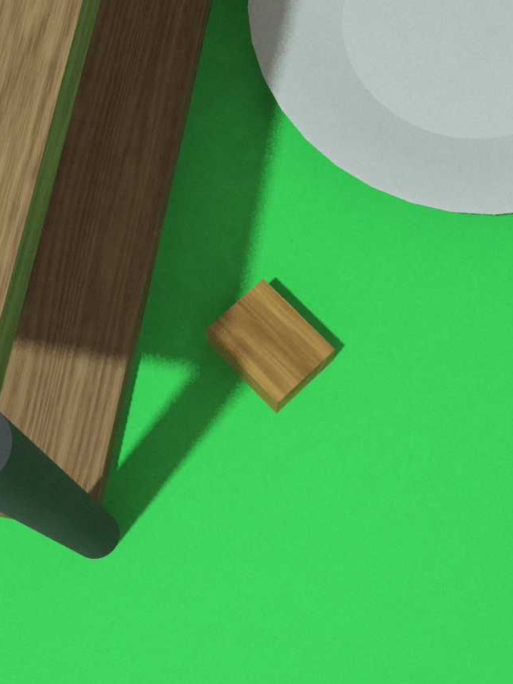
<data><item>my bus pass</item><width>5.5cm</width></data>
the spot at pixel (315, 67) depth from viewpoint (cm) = 50
